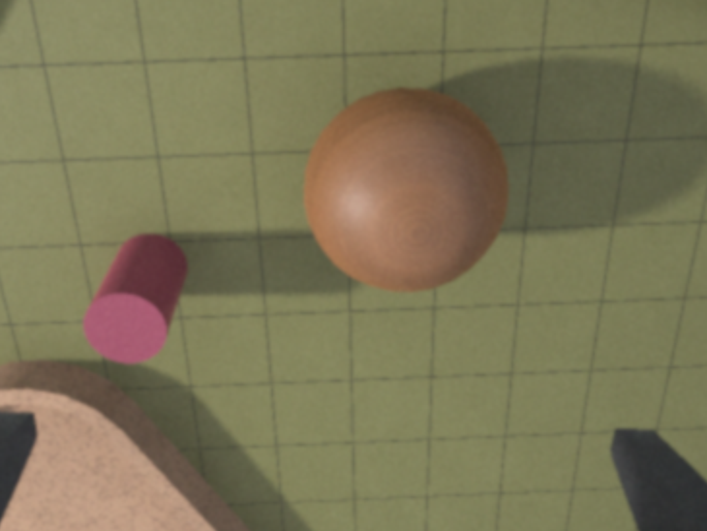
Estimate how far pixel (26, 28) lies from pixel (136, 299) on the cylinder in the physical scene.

99 mm

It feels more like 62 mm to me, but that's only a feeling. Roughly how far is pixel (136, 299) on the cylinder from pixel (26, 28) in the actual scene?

99 mm

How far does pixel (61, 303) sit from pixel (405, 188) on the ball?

161 mm

